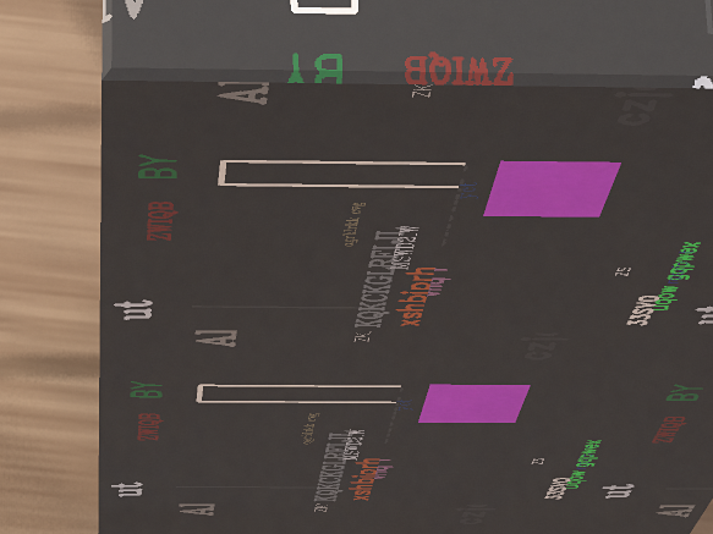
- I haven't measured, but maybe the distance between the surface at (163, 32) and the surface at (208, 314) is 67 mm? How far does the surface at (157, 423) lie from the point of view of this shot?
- Approximately 320 mm.
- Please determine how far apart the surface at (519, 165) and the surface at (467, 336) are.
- Roughly 43 mm in a straight line.
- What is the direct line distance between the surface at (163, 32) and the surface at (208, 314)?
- I get 55 mm.
